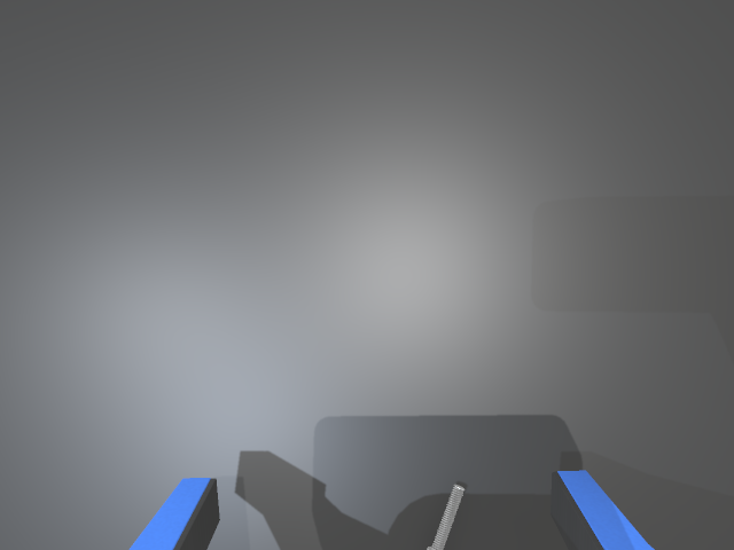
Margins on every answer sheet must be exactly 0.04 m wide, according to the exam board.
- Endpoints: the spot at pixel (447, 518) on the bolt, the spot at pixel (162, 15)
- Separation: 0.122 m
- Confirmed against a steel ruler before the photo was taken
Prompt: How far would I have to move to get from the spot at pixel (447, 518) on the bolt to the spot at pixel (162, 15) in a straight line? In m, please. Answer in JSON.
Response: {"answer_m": 0.122}

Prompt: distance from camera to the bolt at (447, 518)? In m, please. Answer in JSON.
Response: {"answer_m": 0.102}

